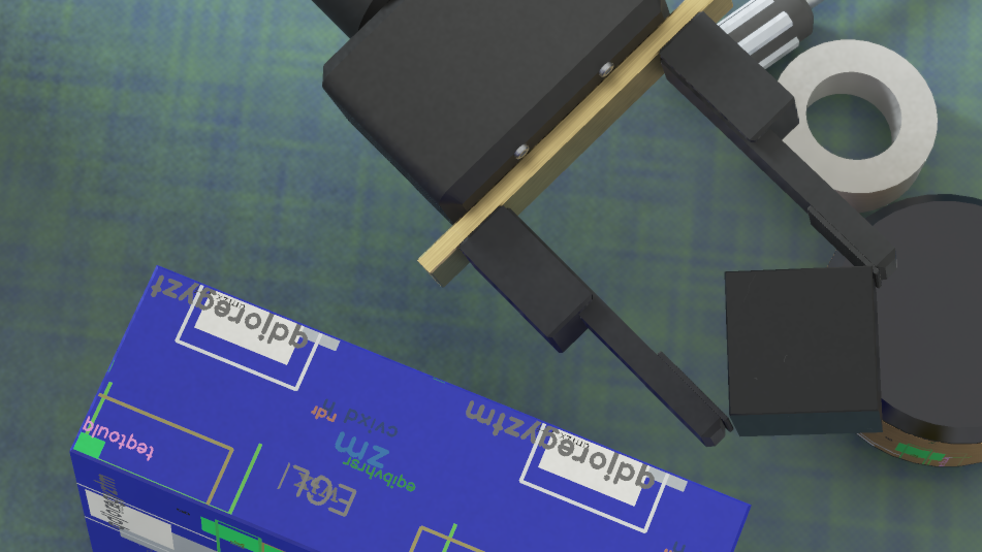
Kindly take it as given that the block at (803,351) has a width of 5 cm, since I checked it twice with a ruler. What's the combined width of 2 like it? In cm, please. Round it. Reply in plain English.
It works out to 10 cm.
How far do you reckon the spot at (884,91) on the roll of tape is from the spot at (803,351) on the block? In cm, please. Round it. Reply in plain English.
Going straight from the spot at (884,91) on the roll of tape to the spot at (803,351) on the block covers 25 cm.
